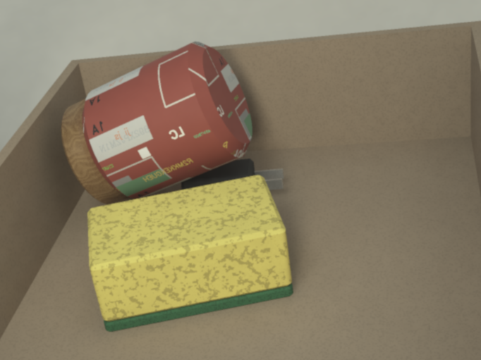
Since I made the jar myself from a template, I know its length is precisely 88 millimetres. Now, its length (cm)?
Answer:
8.8 cm.
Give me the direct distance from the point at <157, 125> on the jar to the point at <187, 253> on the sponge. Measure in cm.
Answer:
7.4 cm.
